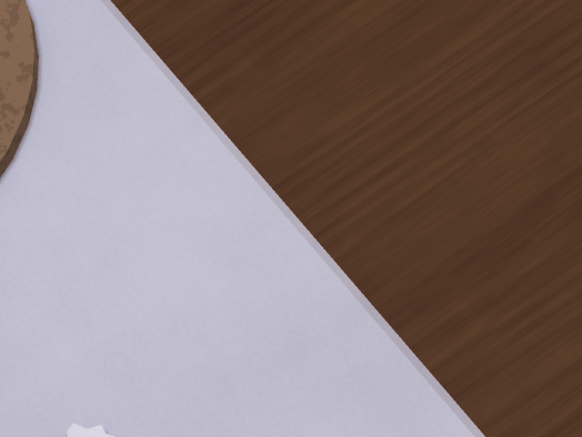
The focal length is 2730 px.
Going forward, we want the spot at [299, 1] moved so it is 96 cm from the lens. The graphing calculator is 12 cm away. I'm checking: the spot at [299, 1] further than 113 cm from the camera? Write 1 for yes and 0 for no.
1
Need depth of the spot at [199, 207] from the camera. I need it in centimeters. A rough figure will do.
54 cm
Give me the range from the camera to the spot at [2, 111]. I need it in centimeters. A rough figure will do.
55 cm
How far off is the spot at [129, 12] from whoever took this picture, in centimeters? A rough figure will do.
164 cm
